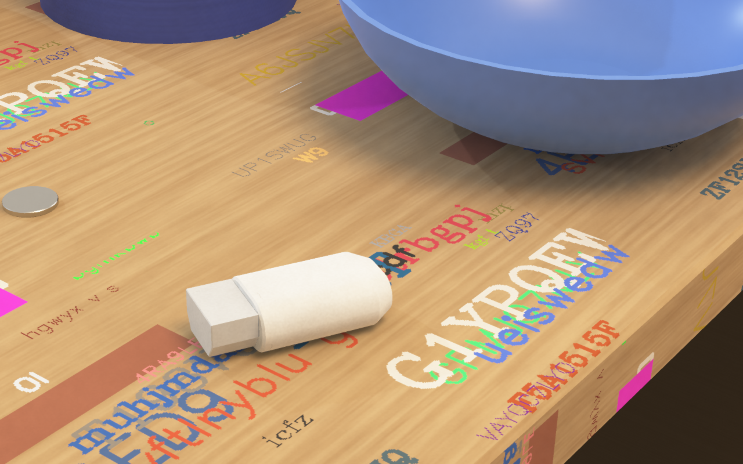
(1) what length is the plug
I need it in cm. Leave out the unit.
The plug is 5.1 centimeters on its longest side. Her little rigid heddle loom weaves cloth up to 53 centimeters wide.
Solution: 5.1
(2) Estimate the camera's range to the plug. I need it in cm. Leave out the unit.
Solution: 35.6
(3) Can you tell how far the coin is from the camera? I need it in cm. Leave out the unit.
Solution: 42.1
